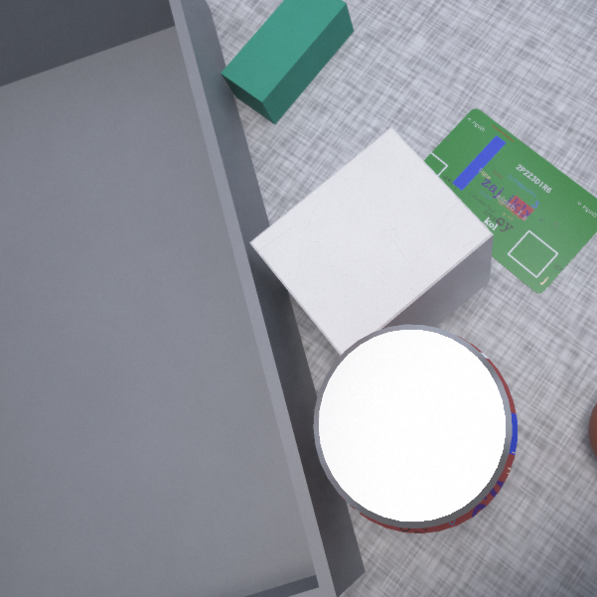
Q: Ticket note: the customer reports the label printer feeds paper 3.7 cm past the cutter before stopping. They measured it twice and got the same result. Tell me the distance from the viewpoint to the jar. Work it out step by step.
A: Physical span ≈ 6.1 cm
Edge pixels: (314, 429), (517, 429)
Span in the image = 517 - 314 = 203 px
Focal length ≈ 780 px
Depth = focal length · physical span / span in the image = 780 · 6.1 / 203 = 23.4 cm
